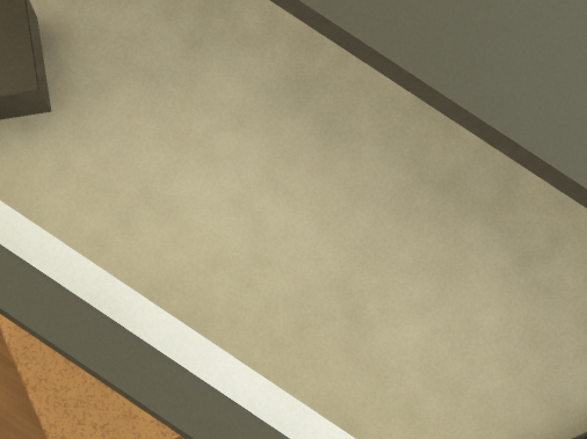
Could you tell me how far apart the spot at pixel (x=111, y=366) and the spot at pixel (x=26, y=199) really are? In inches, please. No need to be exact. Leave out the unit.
4
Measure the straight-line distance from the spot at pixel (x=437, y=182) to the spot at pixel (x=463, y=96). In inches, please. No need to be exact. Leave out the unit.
4
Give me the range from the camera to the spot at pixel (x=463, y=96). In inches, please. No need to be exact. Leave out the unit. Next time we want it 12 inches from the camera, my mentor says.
11
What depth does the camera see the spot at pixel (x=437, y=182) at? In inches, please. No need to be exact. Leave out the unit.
15
